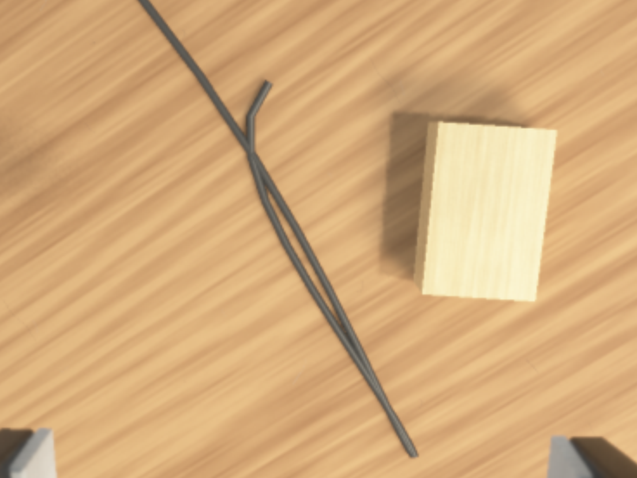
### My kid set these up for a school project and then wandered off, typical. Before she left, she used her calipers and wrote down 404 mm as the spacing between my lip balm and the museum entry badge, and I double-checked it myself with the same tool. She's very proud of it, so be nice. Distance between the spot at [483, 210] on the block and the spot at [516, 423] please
112 mm

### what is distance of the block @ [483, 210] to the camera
346 mm

